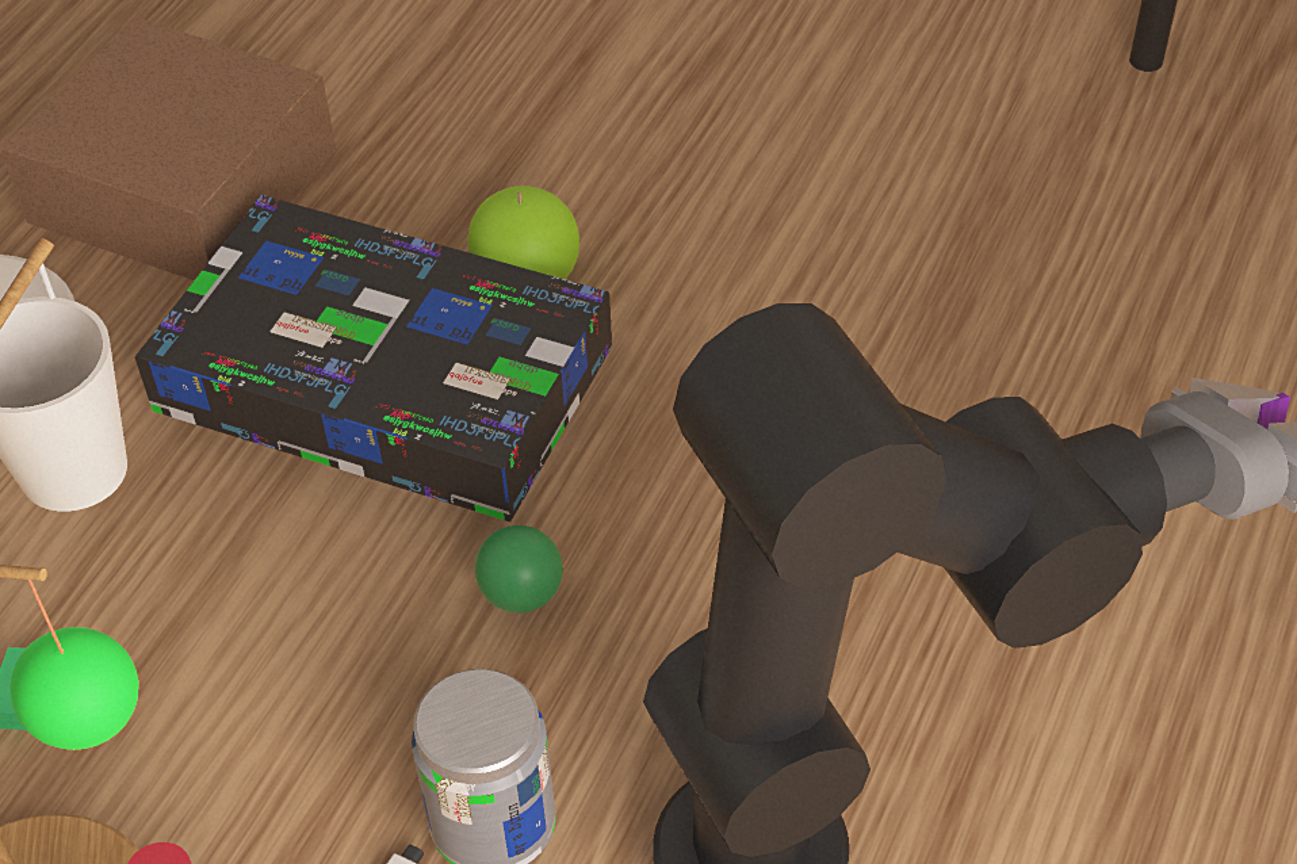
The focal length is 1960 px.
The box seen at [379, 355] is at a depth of 133.8cm.
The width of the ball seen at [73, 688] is 5.5cm.
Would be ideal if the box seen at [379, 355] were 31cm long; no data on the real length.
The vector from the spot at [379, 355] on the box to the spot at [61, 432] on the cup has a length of 45.1cm.
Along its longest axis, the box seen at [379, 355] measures 28.6cm.
